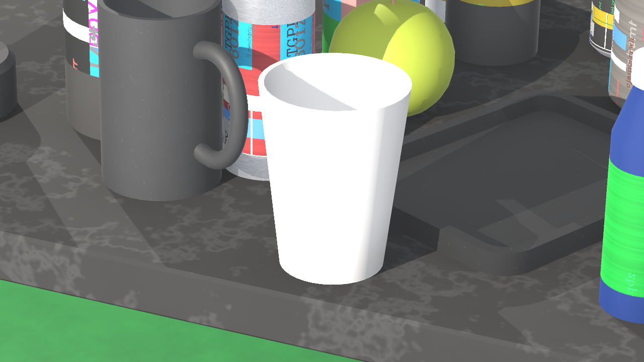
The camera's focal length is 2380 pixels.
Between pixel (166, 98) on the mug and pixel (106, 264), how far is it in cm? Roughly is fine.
10 centimeters
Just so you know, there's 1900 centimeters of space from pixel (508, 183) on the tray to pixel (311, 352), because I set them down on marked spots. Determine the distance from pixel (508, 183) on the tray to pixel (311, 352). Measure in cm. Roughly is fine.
It looks closer to 121 centimeters, so I'd double-check that 1900 centimeters.
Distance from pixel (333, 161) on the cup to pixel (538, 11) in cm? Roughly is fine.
35 centimeters
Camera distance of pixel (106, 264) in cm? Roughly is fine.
126 centimeters
